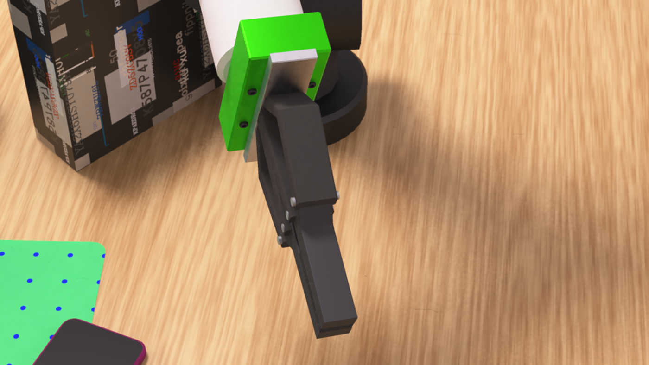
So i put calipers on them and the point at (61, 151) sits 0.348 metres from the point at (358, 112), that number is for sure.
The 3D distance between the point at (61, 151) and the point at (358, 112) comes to 0.348 metres.
